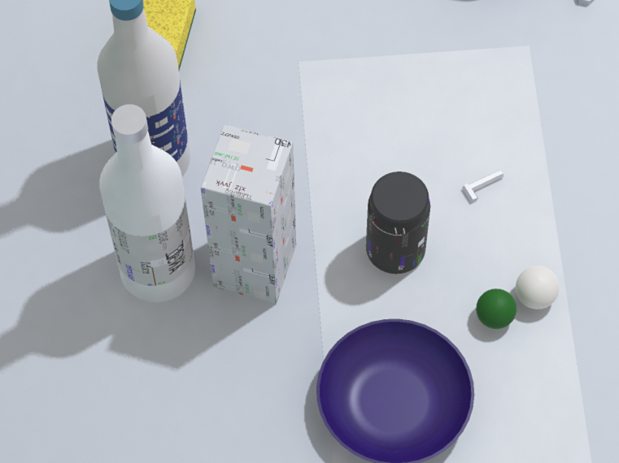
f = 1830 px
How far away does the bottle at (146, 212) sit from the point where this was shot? 5.4 ft.
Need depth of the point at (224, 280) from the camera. 5.9 ft.
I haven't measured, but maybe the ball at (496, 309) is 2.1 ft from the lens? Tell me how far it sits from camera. 5.8 ft.
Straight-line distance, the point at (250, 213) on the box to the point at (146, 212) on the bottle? 0.3 ft.
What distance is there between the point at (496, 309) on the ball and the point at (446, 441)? 0.5 ft.
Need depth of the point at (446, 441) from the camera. 5.7 ft.
